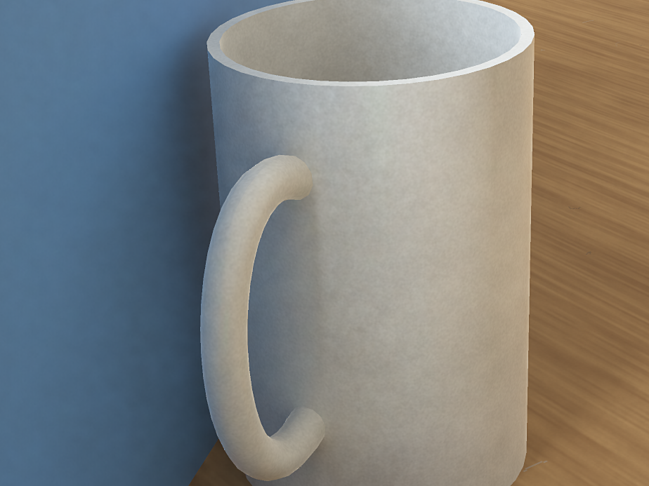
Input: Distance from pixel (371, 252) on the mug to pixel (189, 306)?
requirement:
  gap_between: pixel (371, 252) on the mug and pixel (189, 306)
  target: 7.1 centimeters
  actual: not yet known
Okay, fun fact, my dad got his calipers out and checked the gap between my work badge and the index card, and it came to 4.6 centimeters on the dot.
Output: 6.4 centimeters
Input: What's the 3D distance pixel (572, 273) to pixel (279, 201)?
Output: 19.6 centimeters
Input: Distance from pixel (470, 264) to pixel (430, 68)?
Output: 7 centimeters
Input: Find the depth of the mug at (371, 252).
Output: 31.8 centimeters
